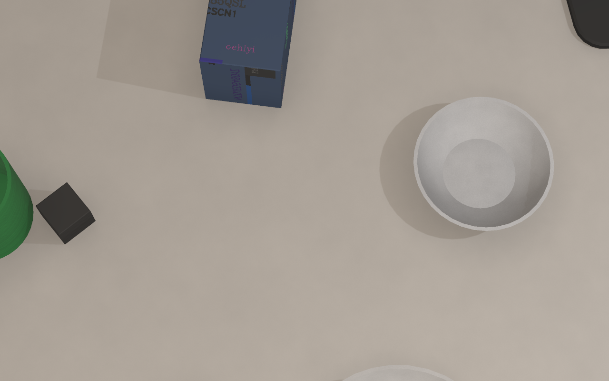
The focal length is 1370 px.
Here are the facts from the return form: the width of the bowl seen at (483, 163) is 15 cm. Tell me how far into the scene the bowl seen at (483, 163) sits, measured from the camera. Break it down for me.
Actual size ≈ 15.0 cm, as given
Endpoints: (413, 163), (553, 163)
Size in pixels = 553 − 413 = 140 px
Distance from the camera = focal length × actual size / size in pixels = 1370 × 15.0 / 140 = 146.8 cm
